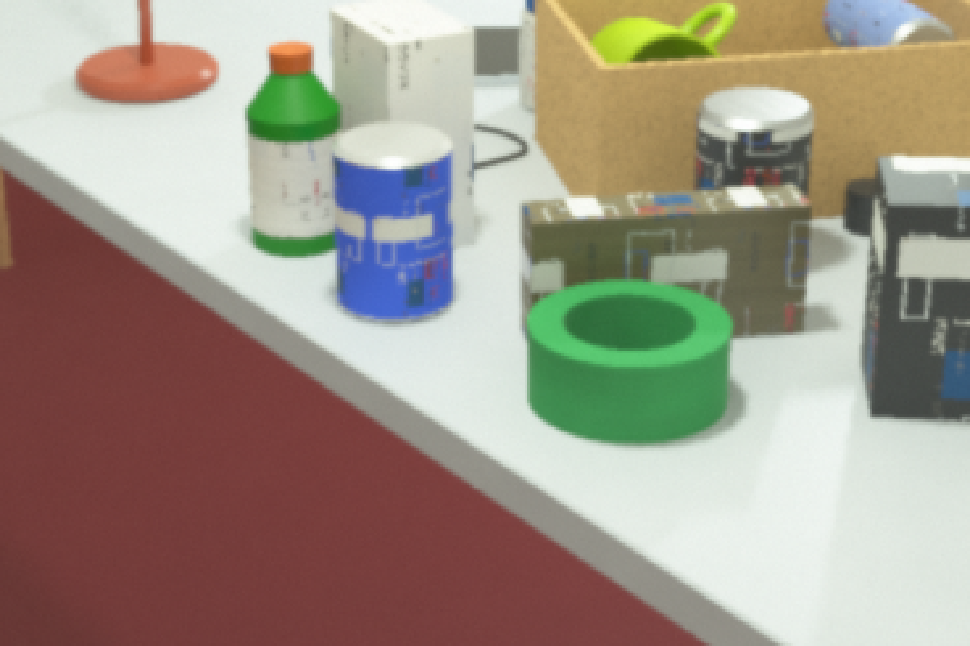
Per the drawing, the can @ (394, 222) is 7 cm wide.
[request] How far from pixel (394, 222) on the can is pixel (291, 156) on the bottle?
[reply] The distance from pixel (291, 156) on the bottle to pixel (394, 222) on the can is 13 cm.
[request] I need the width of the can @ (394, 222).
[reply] For the can @ (394, 222), the width is 7 cm.
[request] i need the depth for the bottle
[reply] Relative to the camera, the bottle sits at a depth of 132 cm.
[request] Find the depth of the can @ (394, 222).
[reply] The distance from the camera to the can @ (394, 222) is 122 cm.
